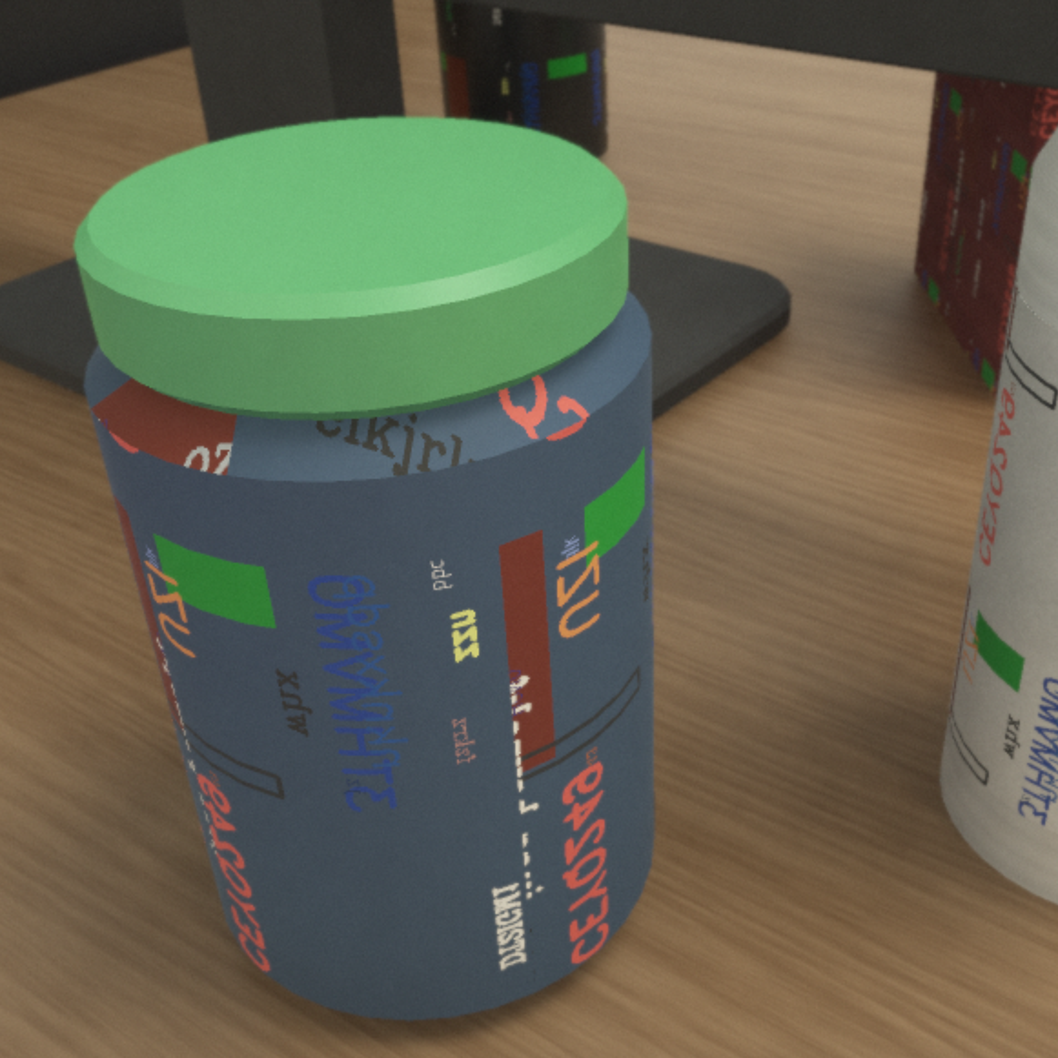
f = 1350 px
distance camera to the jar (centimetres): 15.3
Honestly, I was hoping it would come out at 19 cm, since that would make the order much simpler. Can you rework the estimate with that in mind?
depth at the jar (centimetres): 15.3
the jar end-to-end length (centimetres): 13
